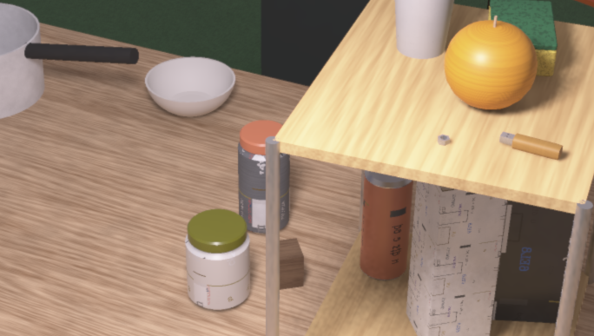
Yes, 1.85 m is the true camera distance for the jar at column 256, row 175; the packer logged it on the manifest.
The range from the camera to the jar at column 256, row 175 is 1.85 m.
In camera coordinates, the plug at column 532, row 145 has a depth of 1.36 m.
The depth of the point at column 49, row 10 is 5.04 m.
